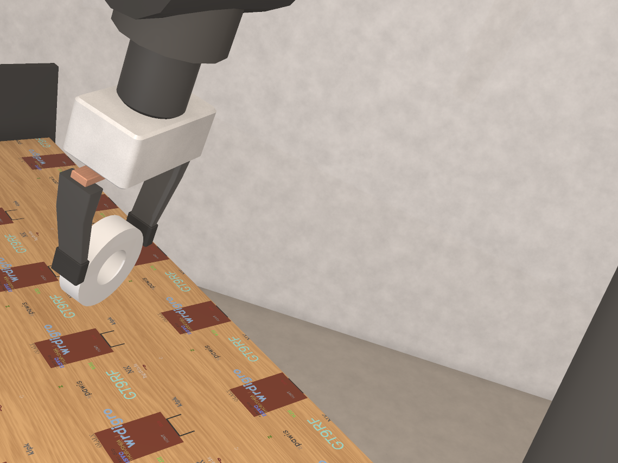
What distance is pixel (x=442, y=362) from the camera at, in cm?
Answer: 263.1 centimeters
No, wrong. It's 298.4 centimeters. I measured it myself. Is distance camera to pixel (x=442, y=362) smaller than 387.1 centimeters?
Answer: yes
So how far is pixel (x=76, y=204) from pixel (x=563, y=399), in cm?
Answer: 36.7 centimeters
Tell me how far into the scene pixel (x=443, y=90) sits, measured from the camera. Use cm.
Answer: 257.2 centimeters
